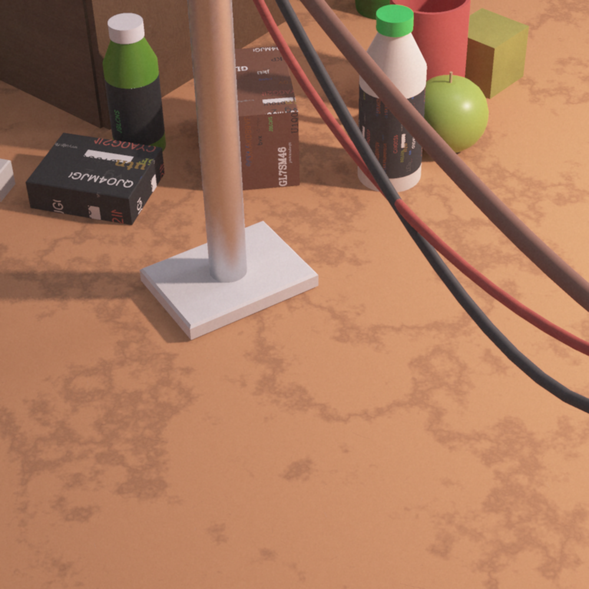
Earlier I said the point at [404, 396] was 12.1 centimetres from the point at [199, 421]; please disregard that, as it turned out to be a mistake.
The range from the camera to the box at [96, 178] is 107.8 centimetres.
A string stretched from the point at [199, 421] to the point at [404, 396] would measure 14.9 centimetres.
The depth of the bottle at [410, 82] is 103.5 centimetres.
